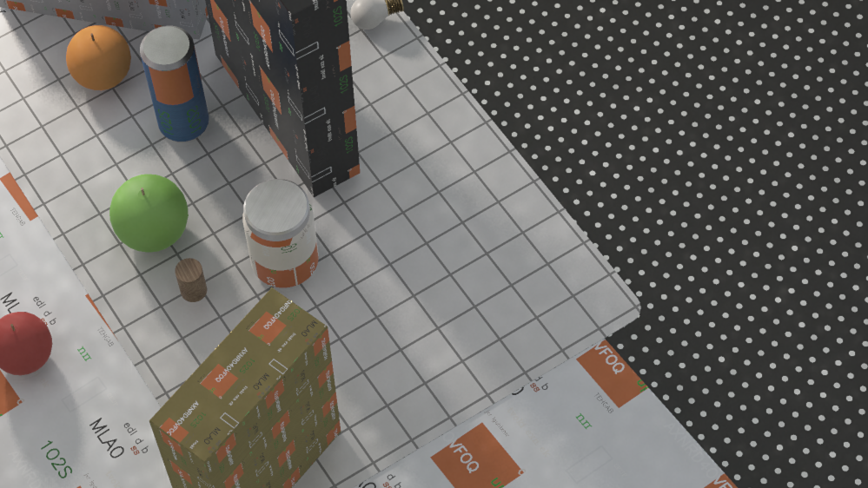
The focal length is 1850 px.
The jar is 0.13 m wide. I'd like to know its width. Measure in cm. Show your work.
Actual size: about 13.0 cm (from the question)
No estimate is needed, so the answer is 13.0 cm.
